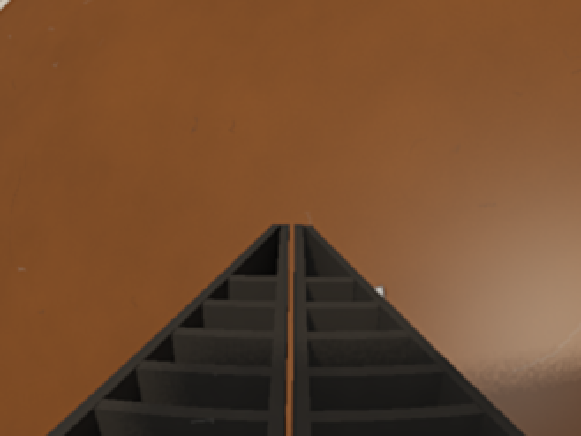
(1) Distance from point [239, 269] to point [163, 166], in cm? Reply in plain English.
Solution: 11.4 centimeters or so.
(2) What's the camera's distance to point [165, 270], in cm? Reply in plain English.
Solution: Looks like 18.3 centimeters.
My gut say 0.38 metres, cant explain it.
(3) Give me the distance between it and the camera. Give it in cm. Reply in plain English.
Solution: Point [165, 270] sits about 18.3 centimeters away.
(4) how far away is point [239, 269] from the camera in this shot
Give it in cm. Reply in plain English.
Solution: Its depth is about 9.1 centimeters.
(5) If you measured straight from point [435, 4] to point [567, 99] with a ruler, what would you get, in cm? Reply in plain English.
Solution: It comes to 5.5 centimeters.
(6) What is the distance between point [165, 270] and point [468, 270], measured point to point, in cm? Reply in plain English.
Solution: Around 9.7 centimeters.
